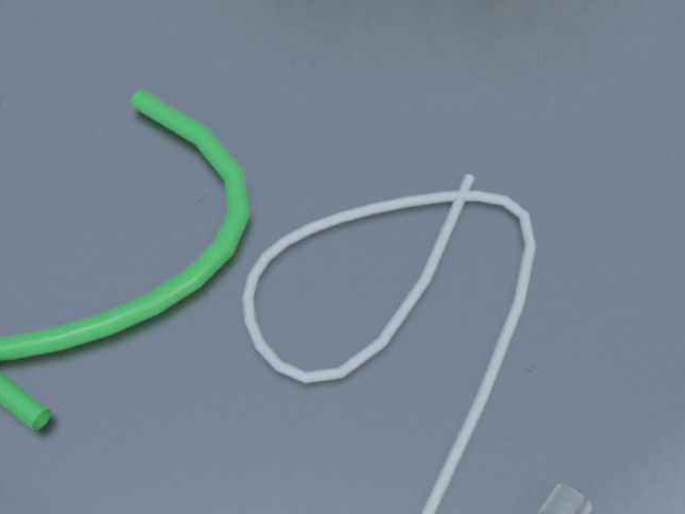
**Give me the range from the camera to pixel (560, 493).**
approx. 25.8 cm

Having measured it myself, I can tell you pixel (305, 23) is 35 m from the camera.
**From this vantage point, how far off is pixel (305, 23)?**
It looks closer to 35.3 cm, so I'd double-check that 35 m.

